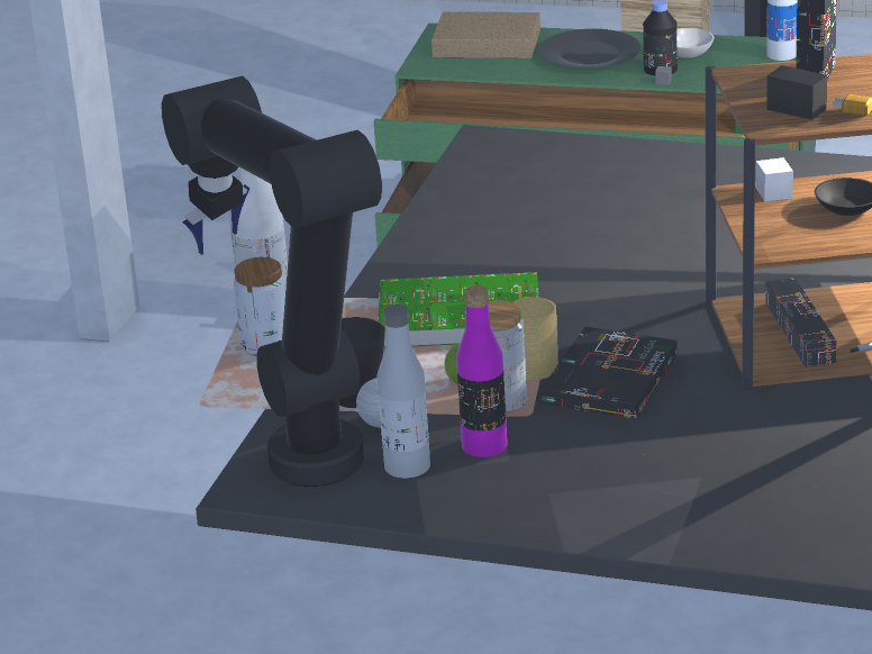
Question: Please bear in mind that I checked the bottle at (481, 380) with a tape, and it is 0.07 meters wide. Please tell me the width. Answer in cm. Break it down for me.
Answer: Real span = 7.0 cm (as stated)
There's nothing to calculate: the width is 7.0 cm.
